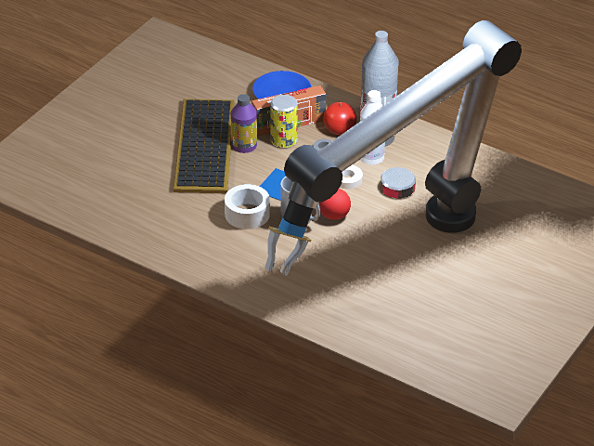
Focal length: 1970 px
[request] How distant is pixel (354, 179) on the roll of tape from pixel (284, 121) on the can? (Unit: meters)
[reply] Around 0.23 metres
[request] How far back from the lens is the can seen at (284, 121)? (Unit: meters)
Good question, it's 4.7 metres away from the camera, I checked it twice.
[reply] 4.7 metres
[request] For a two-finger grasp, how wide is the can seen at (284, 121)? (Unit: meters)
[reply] Around 0.06 metres
